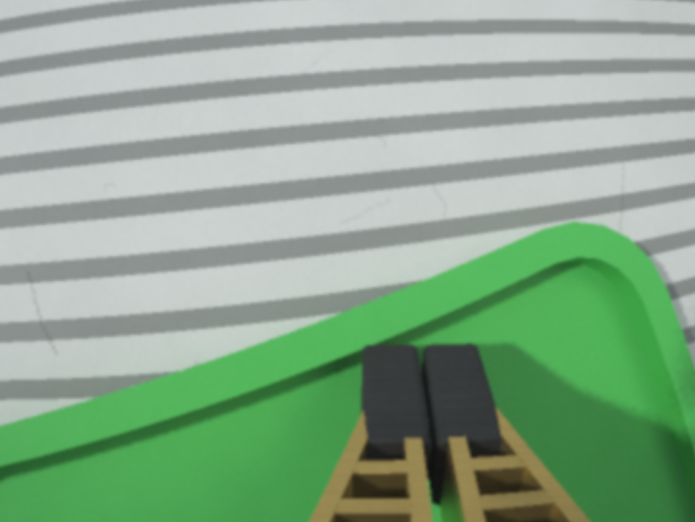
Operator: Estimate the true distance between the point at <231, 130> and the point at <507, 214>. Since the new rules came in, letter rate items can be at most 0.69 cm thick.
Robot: Roughly 6.1 cm
